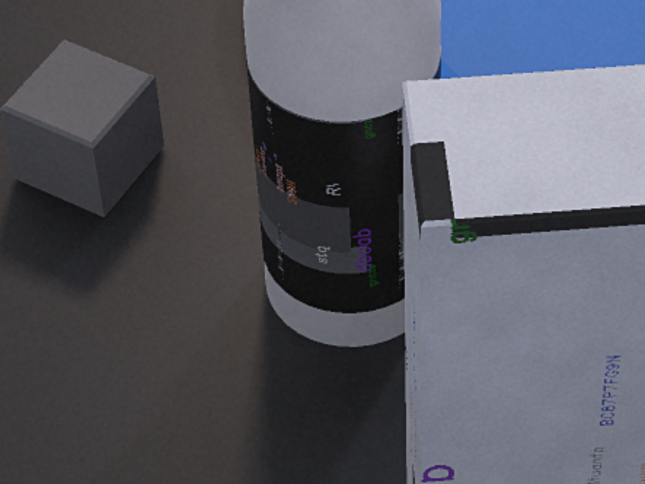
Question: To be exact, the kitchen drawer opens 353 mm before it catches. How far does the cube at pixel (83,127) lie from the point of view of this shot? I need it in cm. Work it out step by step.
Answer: True size ≈ 4.7 cm
Edges: (13, 96), (154, 157)
Apparent size = √((154 − 13)² + (157 − 96)²) = 154 px
Focal length ≈ 2230 px
Distance = focal length × true size / apparent size = 2230 × 4.7 / 154 = 68.1 cm
